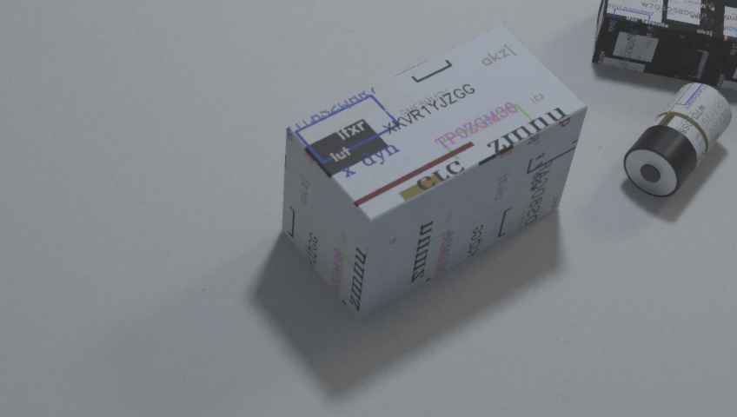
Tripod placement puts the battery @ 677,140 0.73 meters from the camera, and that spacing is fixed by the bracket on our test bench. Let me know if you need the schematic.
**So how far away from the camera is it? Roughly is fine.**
0.73 meters.

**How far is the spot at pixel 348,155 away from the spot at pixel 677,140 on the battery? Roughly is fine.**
0.19 meters.

